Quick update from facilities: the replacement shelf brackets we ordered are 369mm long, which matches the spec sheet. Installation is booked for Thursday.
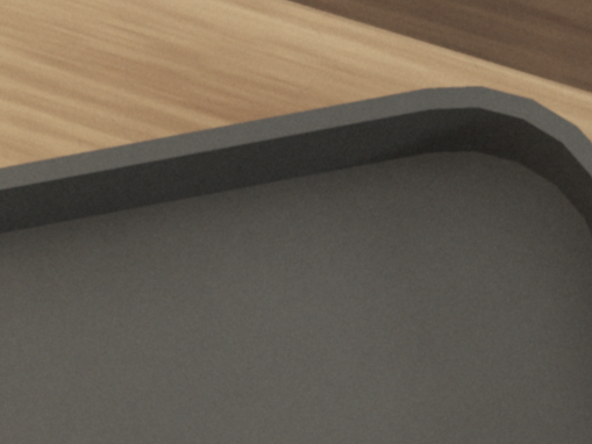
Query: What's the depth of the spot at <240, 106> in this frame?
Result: Roughly 883mm from the viewpoint.
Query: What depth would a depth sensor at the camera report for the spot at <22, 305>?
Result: Its depth is about 861mm.
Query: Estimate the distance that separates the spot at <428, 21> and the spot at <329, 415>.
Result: About 1038mm apart.
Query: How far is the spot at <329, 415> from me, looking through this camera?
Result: Close to 849mm.
